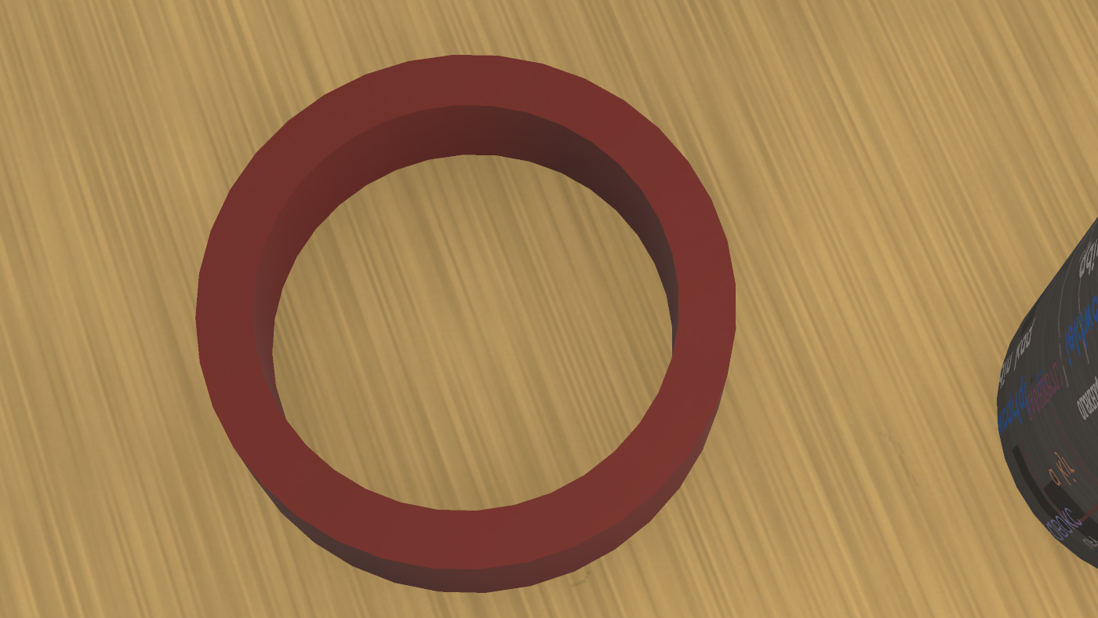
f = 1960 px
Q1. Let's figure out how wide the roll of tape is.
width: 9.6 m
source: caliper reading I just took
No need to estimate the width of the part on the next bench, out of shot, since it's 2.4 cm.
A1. Roughly 9.6 cm. The 9.6 m figure must have the wrong number or unit.

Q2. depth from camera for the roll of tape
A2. I'd estimate 37 cm.

